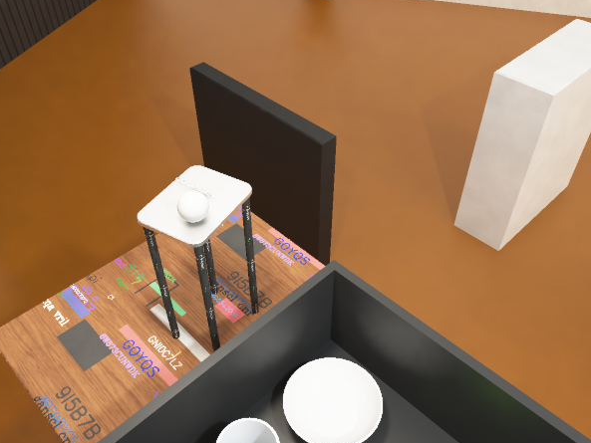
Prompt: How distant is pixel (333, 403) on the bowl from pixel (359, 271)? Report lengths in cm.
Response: approximately 112.5 centimetres

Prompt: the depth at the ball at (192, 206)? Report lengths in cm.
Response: approximately 68.5 centimetres

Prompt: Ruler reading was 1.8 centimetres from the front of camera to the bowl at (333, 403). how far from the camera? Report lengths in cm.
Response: That 1.8 centimetres doesn't fit this picture. I'd estimate 81.4 centimetres.

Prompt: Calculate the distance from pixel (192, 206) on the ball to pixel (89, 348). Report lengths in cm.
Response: approximately 36.6 centimetres

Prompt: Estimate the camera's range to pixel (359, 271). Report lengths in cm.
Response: approximately 192.4 centimetres

